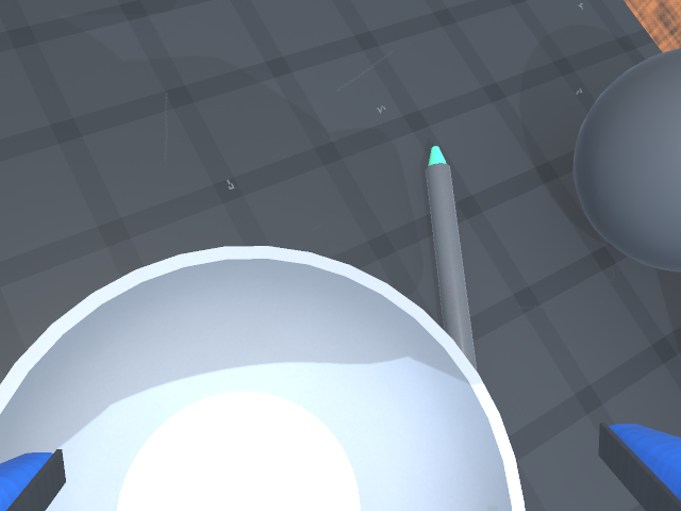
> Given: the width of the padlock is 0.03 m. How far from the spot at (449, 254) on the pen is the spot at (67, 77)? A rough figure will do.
Around 0.12 m.
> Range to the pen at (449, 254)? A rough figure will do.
The camera is 0.19 m from the pen at (449, 254).
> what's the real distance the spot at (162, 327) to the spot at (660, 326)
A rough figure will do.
About 0.16 m.
